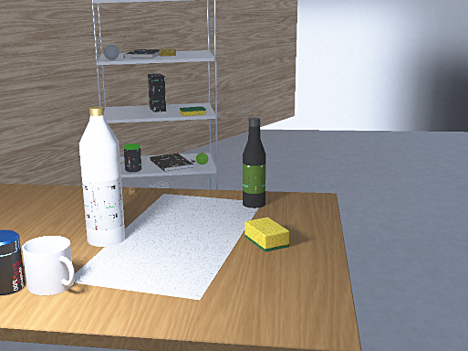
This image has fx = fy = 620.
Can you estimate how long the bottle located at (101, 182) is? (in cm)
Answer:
31.5
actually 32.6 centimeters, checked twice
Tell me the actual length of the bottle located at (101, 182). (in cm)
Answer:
32.6
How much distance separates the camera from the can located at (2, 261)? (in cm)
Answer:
123
